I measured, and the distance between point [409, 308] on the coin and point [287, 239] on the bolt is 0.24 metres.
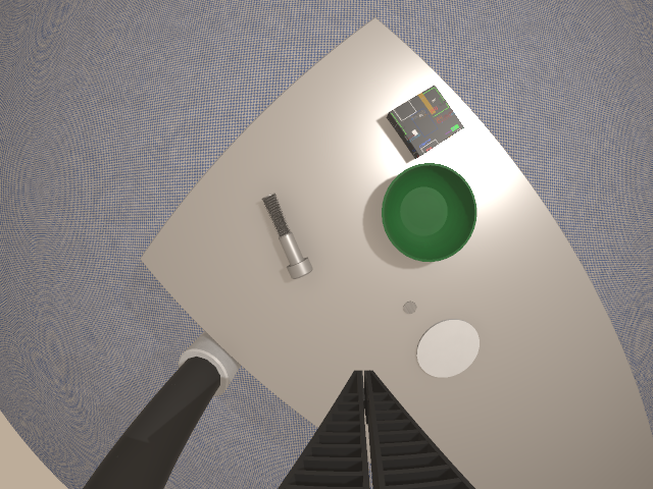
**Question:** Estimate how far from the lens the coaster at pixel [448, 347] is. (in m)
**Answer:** ~0.53 metres.

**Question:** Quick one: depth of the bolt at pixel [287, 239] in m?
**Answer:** ~0.49 metres.

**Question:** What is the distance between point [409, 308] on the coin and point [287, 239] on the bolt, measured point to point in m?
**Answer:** 0.24 metres.

